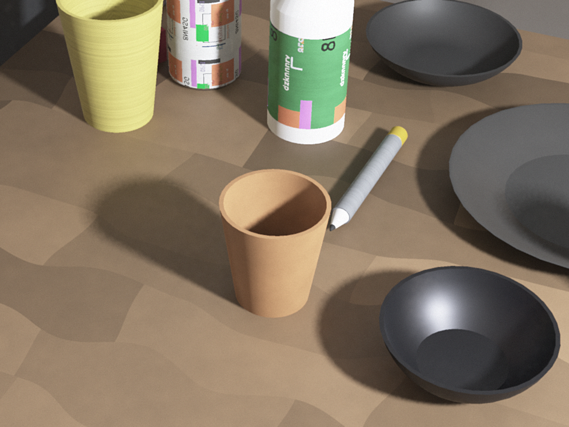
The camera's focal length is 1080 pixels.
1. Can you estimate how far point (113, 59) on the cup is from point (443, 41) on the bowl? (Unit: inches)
Around 13.7 in.
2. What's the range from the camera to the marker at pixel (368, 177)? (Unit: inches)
Around 33.8 in.
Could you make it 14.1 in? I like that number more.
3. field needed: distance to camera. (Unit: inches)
Around 33.8 in.
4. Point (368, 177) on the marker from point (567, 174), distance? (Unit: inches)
Around 6.6 in.
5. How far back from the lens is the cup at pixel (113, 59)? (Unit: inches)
Around 34.1 in.
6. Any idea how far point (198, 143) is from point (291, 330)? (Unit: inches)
Around 9.1 in.
